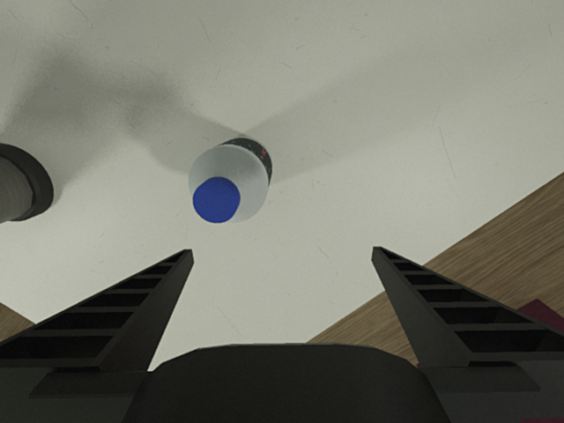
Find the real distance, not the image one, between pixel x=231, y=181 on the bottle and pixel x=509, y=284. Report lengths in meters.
1.635
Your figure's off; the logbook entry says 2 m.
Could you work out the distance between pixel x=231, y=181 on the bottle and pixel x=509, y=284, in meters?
2
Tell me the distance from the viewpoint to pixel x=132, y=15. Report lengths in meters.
0.292
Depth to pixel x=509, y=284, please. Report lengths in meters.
1.529
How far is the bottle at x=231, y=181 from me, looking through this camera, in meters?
0.214
